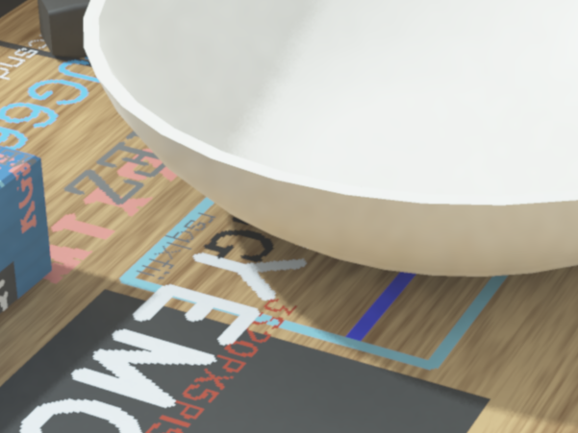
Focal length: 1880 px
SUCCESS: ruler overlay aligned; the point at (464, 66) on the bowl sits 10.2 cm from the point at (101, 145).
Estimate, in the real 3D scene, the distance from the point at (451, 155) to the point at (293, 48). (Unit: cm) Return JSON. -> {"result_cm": 6}
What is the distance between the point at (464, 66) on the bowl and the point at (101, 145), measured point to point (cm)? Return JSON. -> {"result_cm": 10.2}
